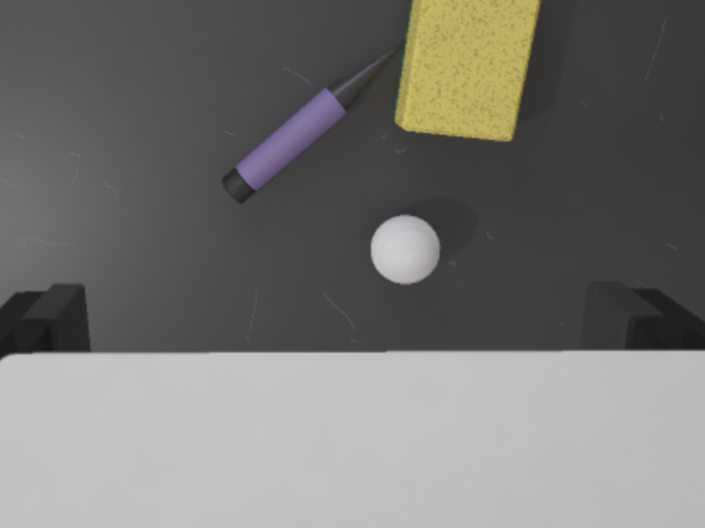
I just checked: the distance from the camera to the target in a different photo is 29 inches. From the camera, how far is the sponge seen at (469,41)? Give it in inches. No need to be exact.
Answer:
14 inches
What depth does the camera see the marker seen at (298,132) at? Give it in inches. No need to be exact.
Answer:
15 inches
